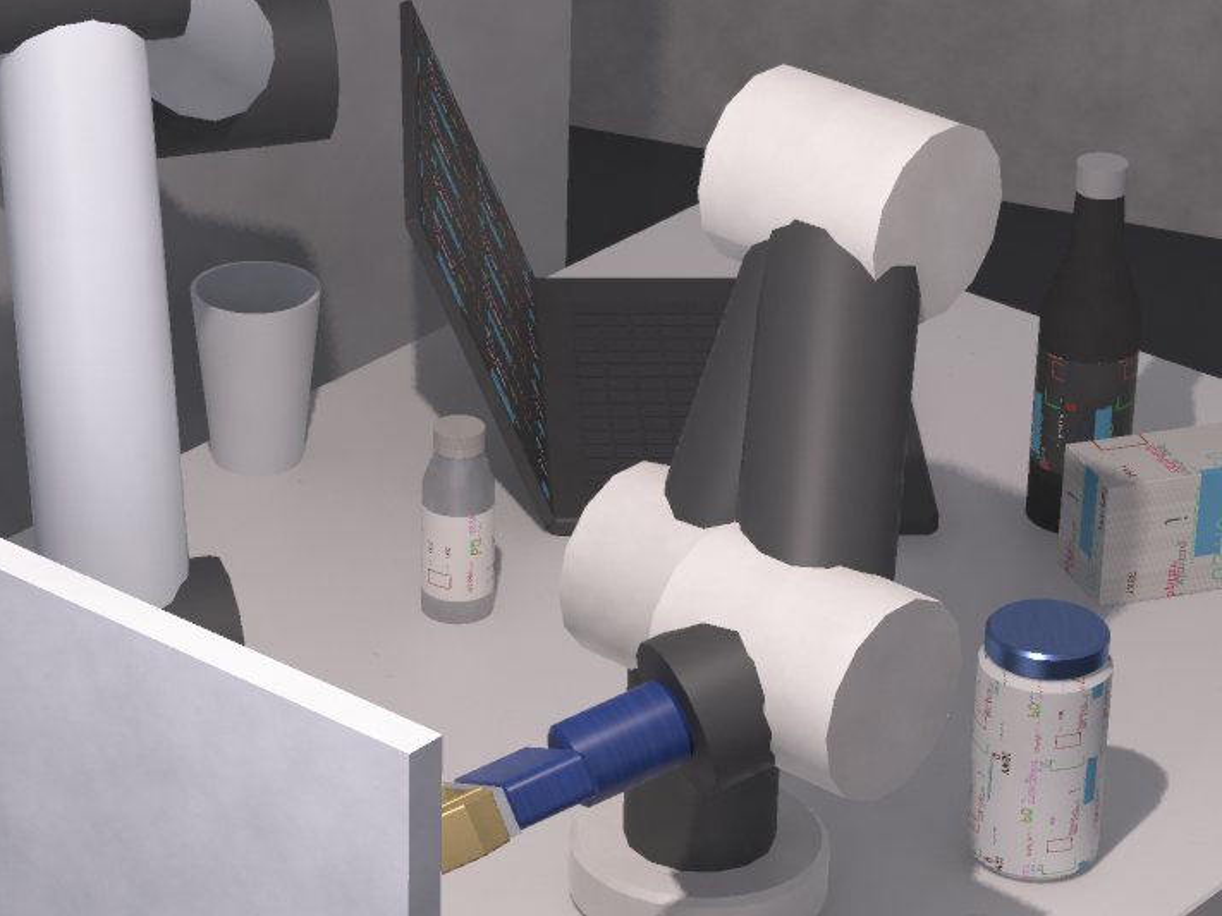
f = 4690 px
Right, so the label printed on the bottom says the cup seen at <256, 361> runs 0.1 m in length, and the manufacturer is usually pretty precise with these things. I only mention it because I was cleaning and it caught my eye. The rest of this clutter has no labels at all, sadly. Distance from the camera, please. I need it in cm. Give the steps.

Actual size = 10.0 cm (from the question)
Edge pixels: (256, 262), (256, 475)
Apparent size = 475 − 262 = 213 px
Depth = focal length × actual size / apparent size = 4690 × 10.0 / 213 = 220.2 cm
